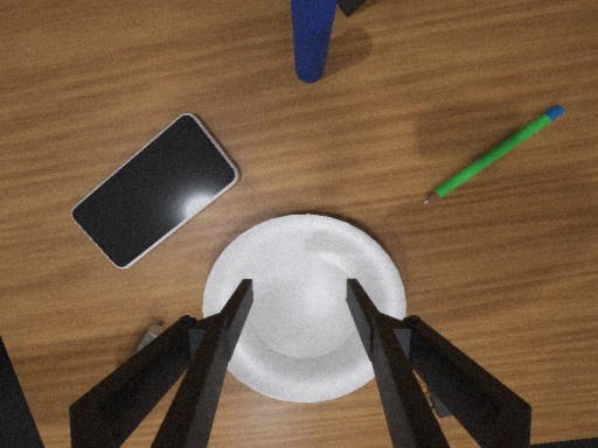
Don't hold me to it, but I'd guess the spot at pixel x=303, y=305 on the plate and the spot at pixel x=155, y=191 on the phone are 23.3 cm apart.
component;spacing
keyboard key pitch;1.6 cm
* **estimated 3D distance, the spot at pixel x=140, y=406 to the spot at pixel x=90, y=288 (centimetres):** 24.9
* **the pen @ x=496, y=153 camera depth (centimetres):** 22.5
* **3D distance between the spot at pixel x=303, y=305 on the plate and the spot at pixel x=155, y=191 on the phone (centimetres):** 18.4
